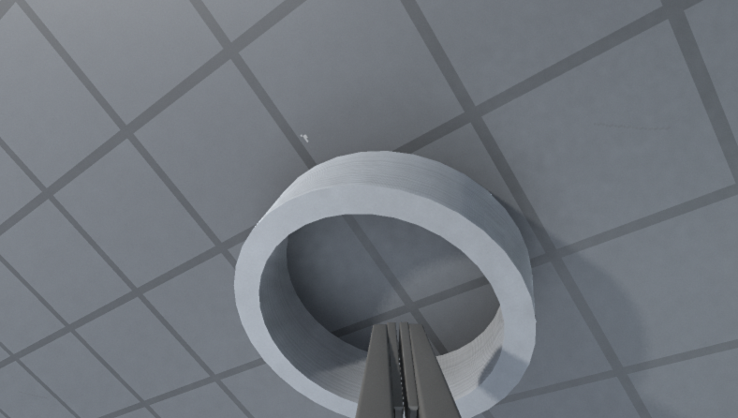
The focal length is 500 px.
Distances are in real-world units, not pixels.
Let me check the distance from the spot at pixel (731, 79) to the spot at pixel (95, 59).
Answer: About 17.9 cm apart.
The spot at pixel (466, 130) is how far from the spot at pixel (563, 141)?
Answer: I get 2.6 cm.
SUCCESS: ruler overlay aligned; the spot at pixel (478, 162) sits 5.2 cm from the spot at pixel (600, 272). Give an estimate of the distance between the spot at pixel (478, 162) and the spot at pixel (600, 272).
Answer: It's 5.2 cm, as stated.
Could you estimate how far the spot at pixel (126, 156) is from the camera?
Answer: It's 17.7 cm away.
